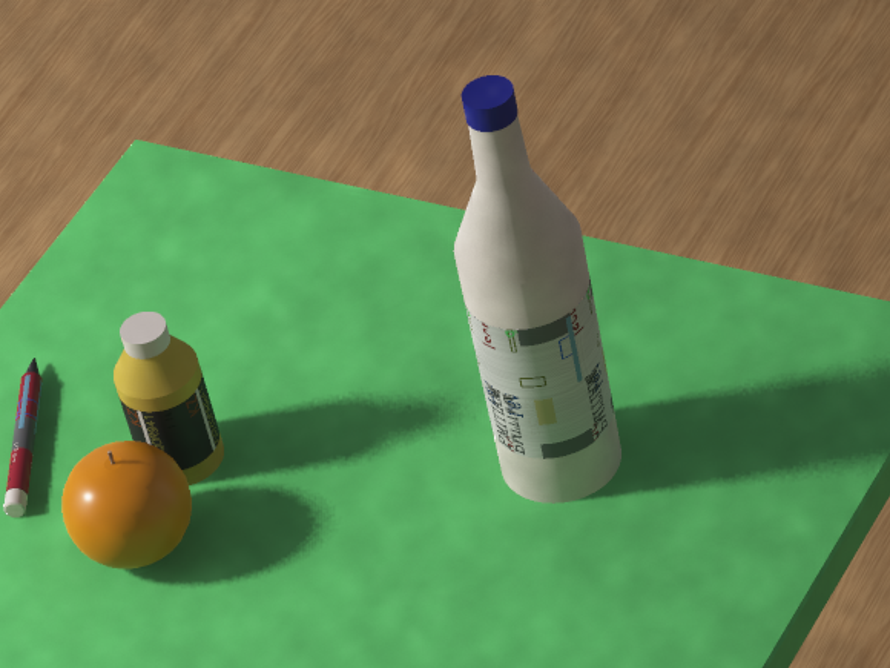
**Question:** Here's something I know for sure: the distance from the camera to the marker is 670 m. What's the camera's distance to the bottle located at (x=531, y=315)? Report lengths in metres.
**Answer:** 2.05 m

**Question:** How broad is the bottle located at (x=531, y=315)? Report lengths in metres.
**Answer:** 0.07 m

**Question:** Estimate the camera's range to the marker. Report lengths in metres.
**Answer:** I think there's been a mix-up: it looks like 2.31 m, not 670 m.

